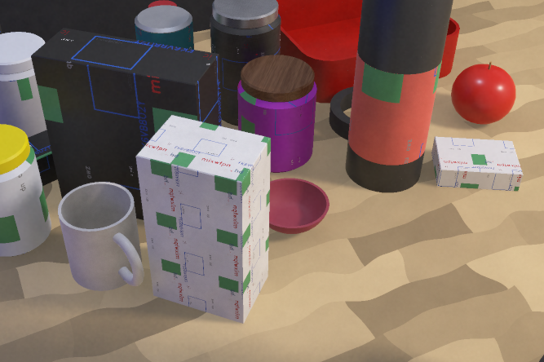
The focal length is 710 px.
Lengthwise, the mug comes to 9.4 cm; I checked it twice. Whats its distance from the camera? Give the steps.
Real span ≈ 9.4 cm (from the question)
Edge pixels: (92, 182), (108, 289)
Span in pixels = √((108 − 92)² + (289 − 182)²) = 108 px
Distance = focal length × real span ÷ span in pixels = 710 × 9.4 ÷ 108 = 61.8 cm
